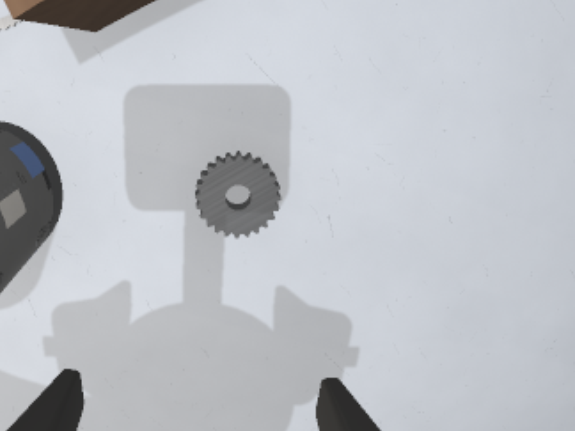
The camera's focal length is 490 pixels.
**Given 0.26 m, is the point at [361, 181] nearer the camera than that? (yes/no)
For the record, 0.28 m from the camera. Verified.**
no

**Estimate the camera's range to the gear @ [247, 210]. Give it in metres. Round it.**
approximately 0.26 m

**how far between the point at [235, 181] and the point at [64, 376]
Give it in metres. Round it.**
approximately 0.15 m

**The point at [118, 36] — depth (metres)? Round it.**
approximately 0.24 m

